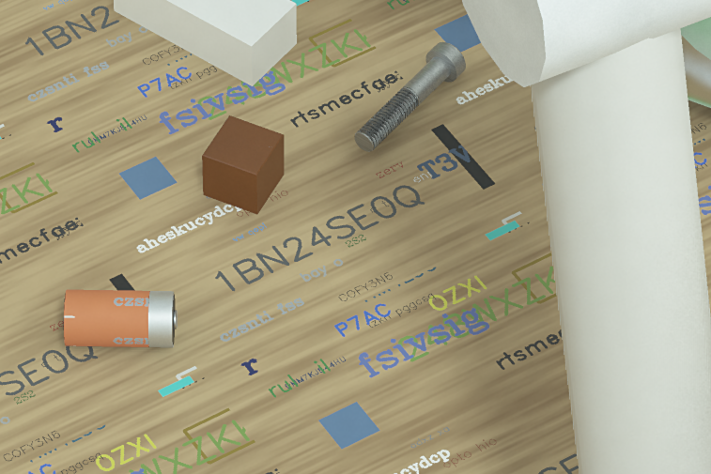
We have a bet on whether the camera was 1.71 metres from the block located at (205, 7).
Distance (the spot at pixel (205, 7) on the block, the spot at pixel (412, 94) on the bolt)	0.11 metres.
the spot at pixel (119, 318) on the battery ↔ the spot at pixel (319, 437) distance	0.11 metres.
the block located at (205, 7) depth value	2.28 metres.
